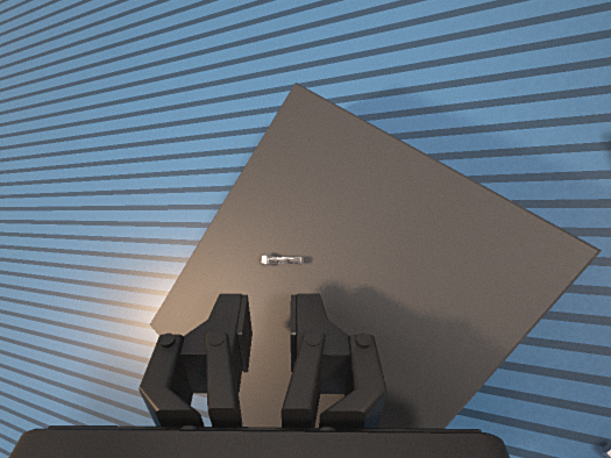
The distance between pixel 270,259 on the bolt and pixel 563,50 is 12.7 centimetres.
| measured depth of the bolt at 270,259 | 13.7 centimetres. |
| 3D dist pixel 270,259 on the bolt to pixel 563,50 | 12.7 centimetres. |
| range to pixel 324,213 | 13.4 centimetres. |
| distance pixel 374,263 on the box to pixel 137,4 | 22.8 centimetres. |
